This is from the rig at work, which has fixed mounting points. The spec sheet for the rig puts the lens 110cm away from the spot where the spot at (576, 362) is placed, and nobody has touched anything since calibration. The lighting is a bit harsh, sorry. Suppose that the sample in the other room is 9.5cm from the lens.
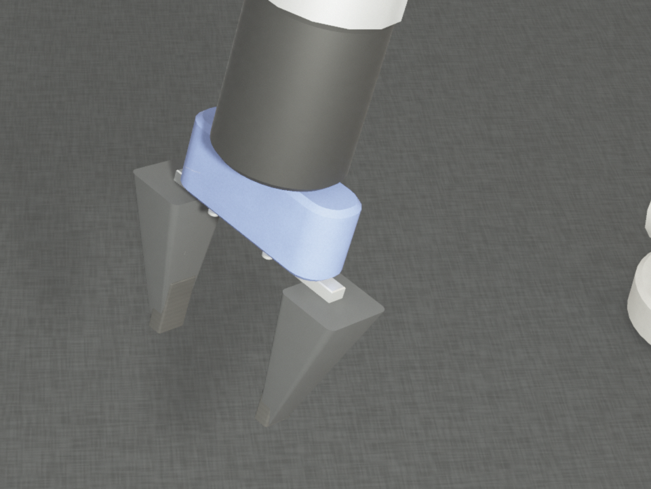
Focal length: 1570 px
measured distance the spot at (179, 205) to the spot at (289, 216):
6.4cm
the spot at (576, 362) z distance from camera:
110cm
